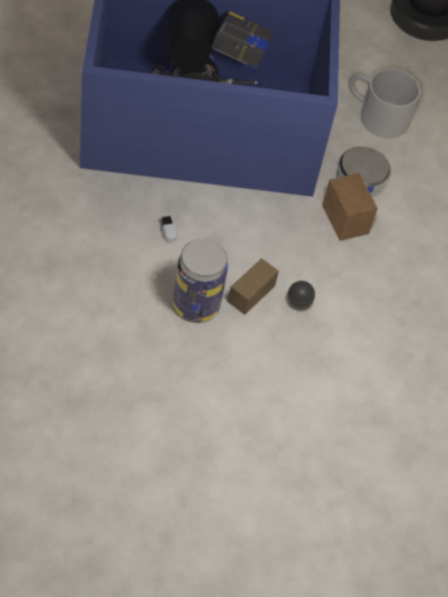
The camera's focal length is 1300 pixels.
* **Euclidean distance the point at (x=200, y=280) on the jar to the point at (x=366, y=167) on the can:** 0.41m.
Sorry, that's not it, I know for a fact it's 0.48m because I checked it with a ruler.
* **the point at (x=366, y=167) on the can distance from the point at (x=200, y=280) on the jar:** 0.48m.
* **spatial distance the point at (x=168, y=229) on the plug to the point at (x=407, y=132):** 0.55m.
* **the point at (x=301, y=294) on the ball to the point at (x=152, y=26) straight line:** 0.63m.
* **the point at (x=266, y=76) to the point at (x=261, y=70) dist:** 0.02m.
